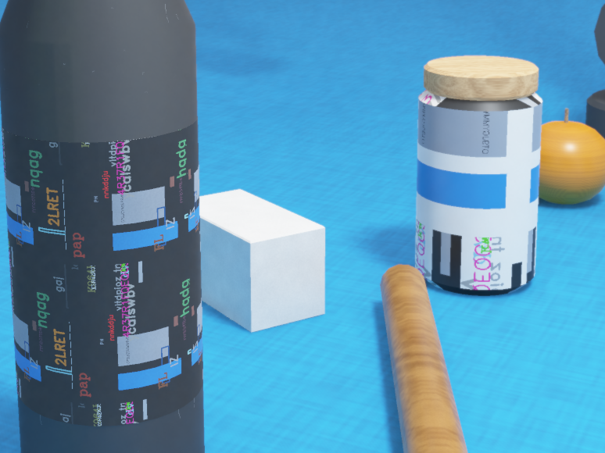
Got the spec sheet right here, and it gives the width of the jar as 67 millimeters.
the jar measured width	67 millimeters
